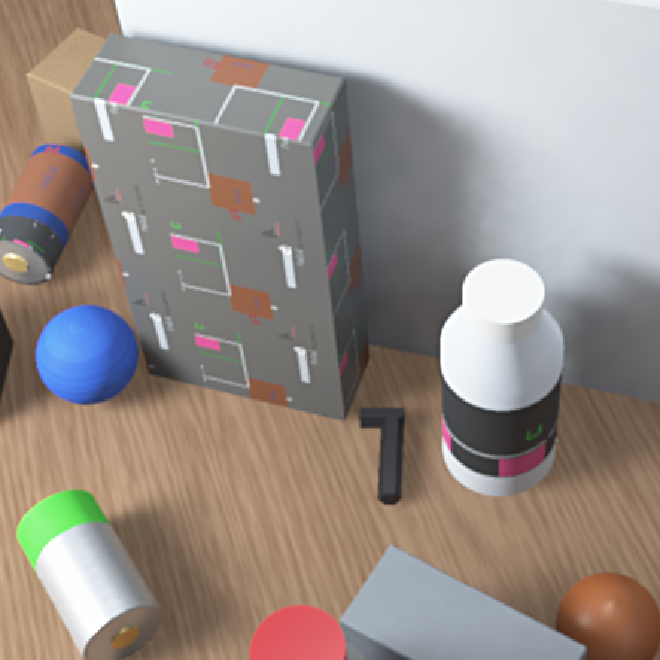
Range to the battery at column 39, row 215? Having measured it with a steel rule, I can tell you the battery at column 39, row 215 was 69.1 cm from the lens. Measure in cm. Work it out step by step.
Depth ≈ 69.1 cm (as stated)
There's nothing to calculate: the depth is 69.1 cm.
